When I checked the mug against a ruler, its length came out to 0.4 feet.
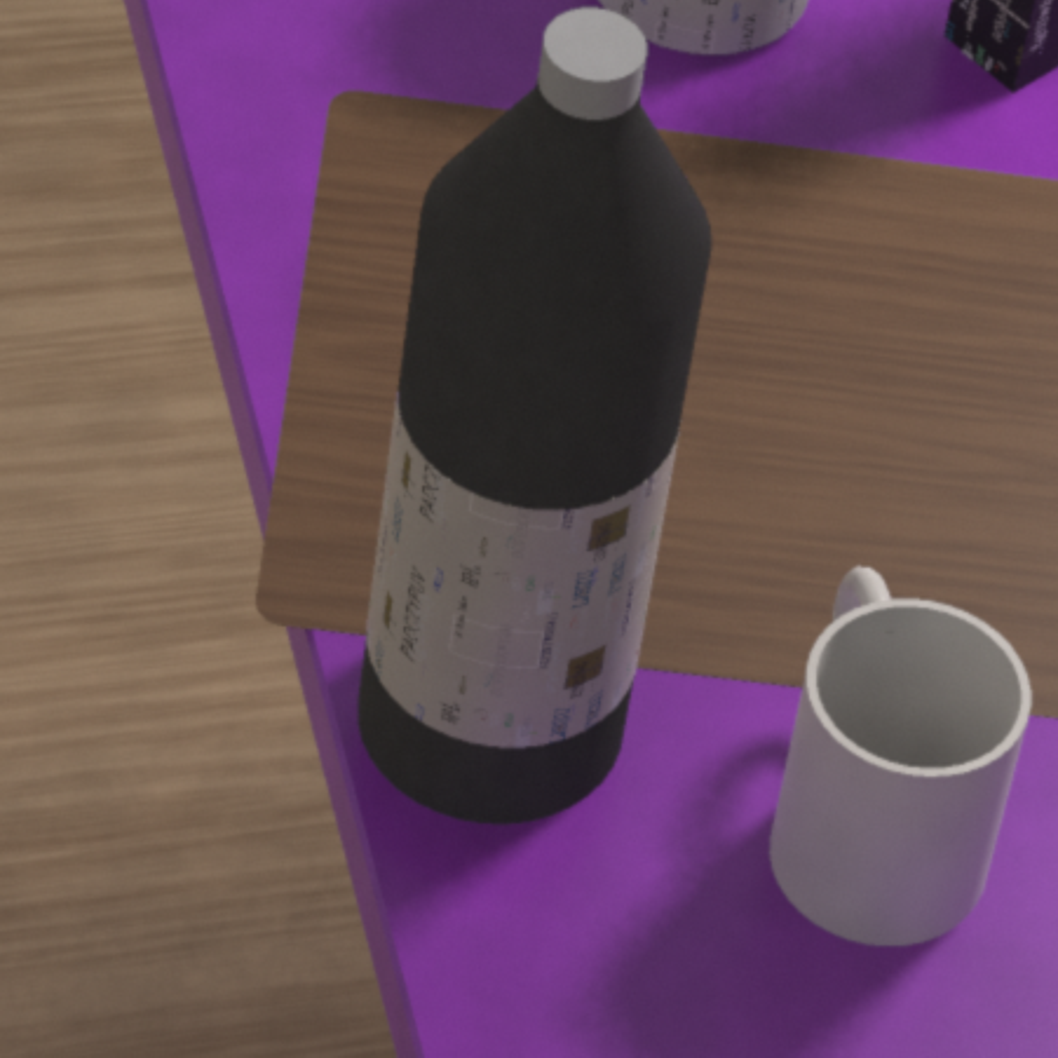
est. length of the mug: 0.4 feet
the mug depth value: 6.5 feet
